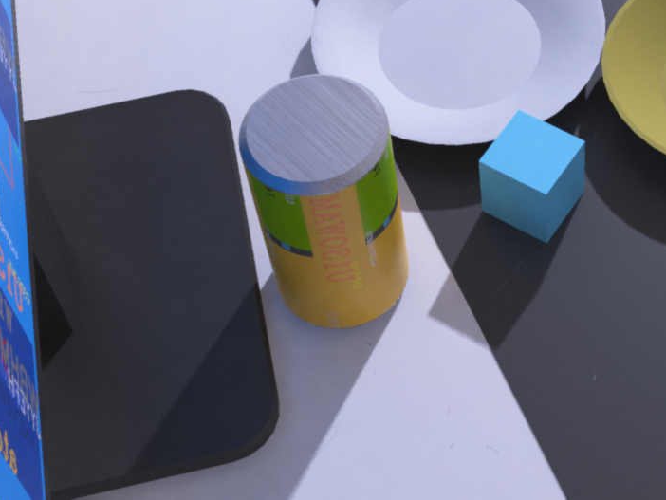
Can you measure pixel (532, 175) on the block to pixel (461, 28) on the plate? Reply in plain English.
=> Approximately 0.139 m.
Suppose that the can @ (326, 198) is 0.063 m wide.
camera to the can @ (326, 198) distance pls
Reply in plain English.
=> The depth is 0.668 m.
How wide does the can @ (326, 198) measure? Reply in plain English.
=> 0.063 m wide.
